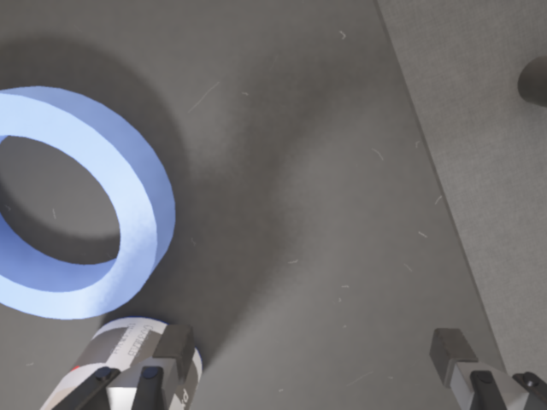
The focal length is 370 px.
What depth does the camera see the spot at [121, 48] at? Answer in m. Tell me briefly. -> Estimated at 0.158 meters.
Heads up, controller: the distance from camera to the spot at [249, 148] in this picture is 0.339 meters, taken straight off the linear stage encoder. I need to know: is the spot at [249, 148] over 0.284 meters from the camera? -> Yes
